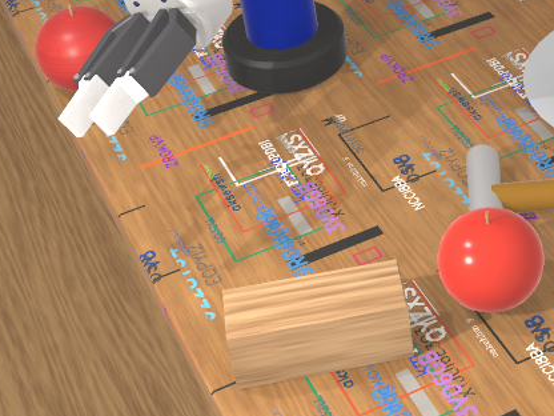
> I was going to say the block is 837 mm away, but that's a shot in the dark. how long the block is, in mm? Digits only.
126
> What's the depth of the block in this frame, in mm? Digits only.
1014
